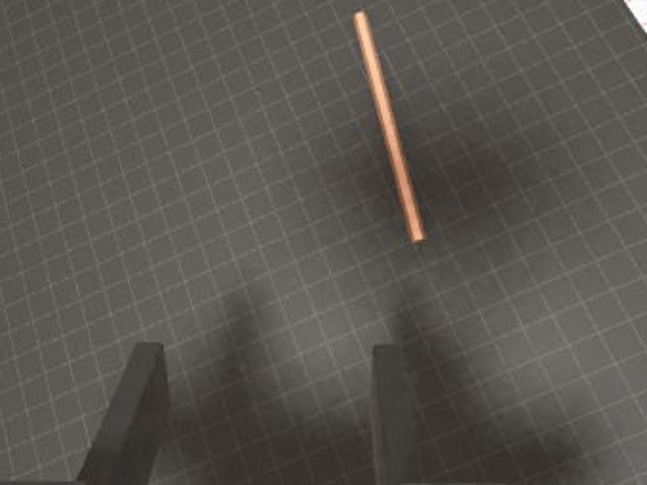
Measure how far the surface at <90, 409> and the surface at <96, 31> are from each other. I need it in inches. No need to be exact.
I'd say 5 inches.

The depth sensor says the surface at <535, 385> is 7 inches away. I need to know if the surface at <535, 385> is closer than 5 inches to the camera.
No.

